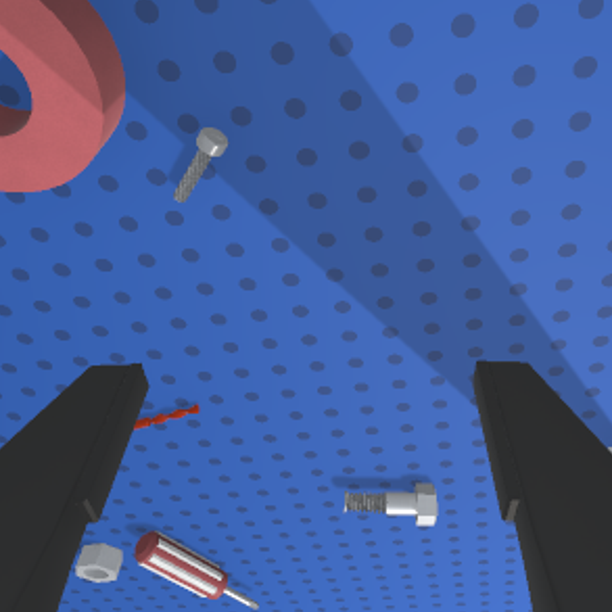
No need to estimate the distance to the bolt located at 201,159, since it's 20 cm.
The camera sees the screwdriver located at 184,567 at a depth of 43.3 cm.
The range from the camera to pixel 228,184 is 21.6 cm.
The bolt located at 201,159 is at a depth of 20 cm.
